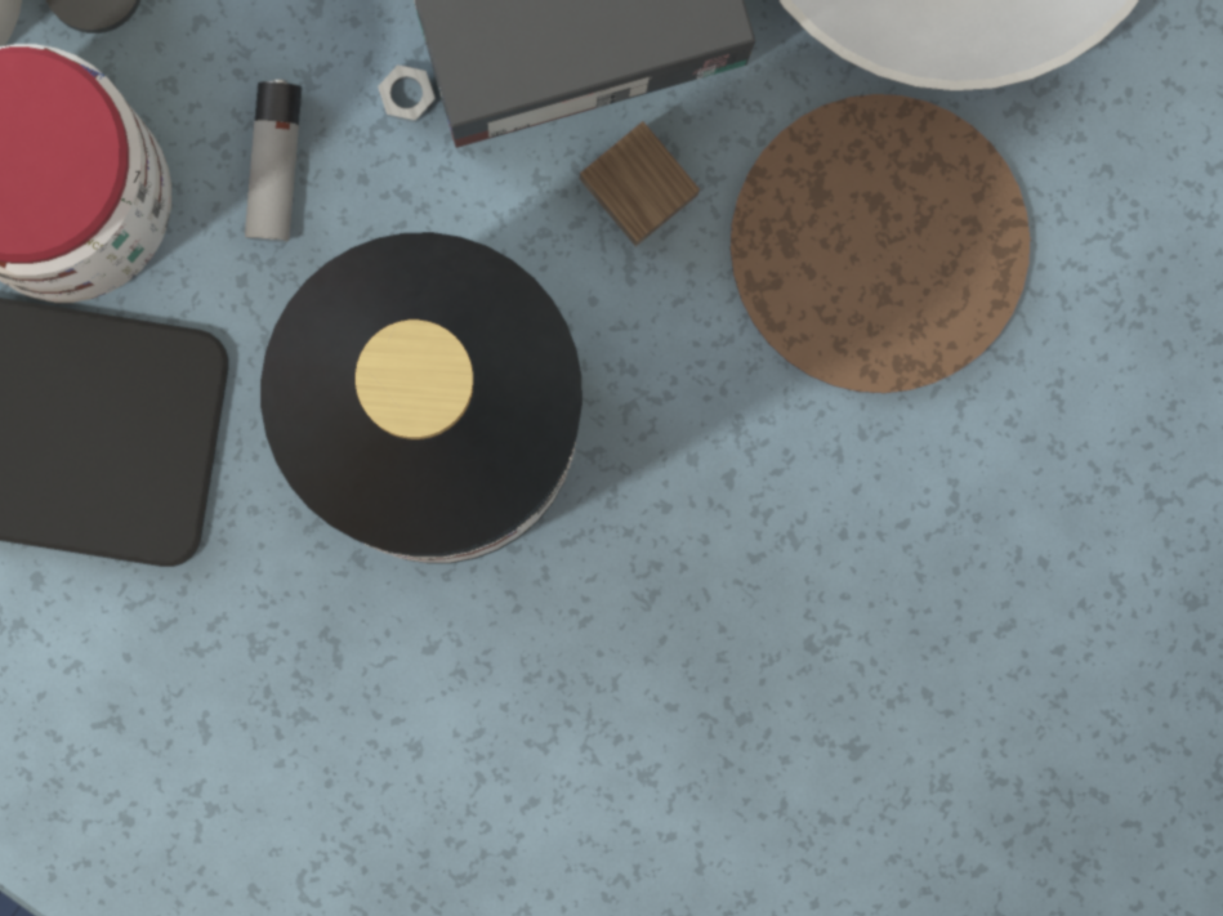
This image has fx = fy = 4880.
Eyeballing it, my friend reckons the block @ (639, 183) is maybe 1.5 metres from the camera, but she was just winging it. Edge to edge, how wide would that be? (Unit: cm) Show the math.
Distance ~ 154.0 cm
Edges: (607, 210), (672, 156)
Apparent size = sqrt((672 - 607)**2 + (210 - 156)**2) = 85 px
True size = distance * apparent size / focal length = 154.0 * 85 / 4880 = 2.7 cm
